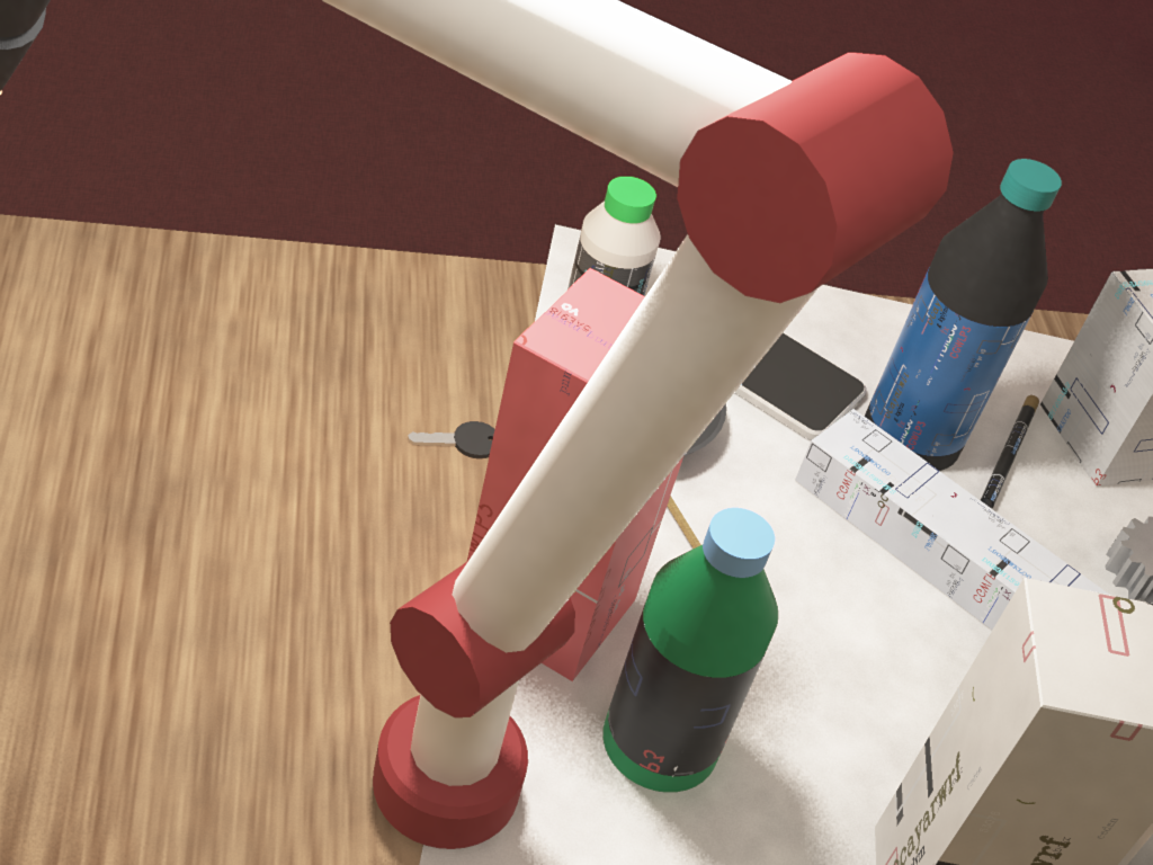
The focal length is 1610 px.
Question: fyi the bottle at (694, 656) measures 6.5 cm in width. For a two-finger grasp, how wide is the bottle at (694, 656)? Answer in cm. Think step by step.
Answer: True span = 6.5 cm (from the question)
So the width is 6.5 cm.
